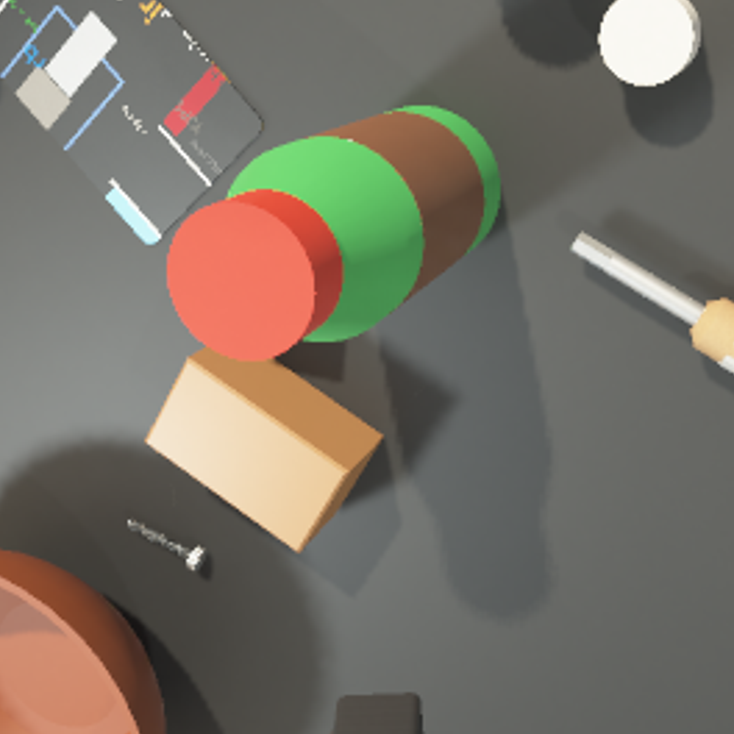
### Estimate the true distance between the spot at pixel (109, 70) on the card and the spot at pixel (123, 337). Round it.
My estimate is 8 cm.

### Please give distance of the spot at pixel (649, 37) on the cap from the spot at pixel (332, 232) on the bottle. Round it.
About 9 cm, straight-line.

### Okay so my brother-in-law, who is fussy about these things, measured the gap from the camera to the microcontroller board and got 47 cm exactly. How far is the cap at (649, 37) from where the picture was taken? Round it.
Roughly 25 cm.

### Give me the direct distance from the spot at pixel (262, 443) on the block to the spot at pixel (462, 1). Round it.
About 13 cm.

